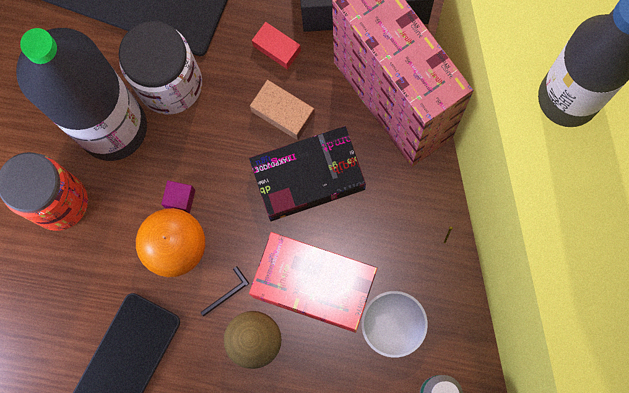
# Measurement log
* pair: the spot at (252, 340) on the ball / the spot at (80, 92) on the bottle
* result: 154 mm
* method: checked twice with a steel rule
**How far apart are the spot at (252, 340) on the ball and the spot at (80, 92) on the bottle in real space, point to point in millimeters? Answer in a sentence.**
The distance from the spot at (252, 340) on the ball to the spot at (80, 92) on the bottle is 154 mm.

